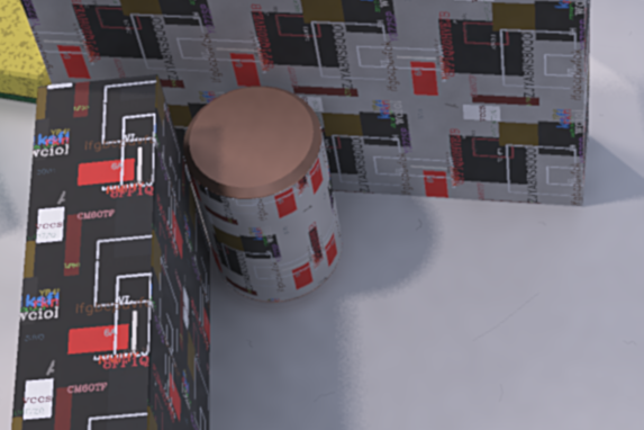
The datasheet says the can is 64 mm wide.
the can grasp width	64 mm
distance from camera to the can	799 mm
